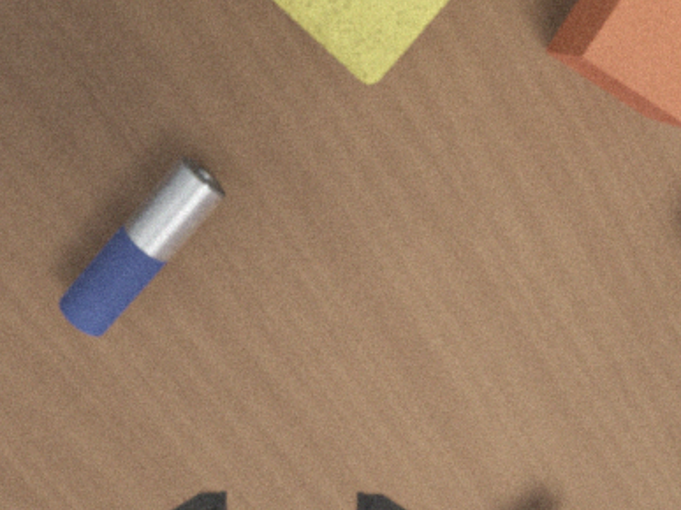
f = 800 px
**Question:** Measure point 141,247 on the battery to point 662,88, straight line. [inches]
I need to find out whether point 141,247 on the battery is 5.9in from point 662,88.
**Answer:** 4.7in

